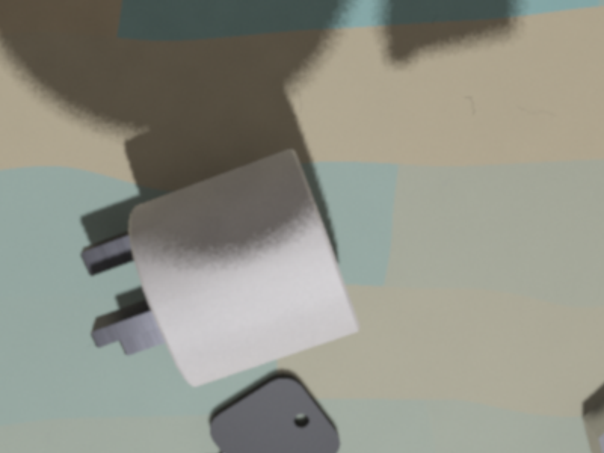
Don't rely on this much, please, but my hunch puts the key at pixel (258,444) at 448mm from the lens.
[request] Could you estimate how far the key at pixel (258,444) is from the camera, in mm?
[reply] about 230mm
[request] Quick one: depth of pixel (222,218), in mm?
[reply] about 178mm
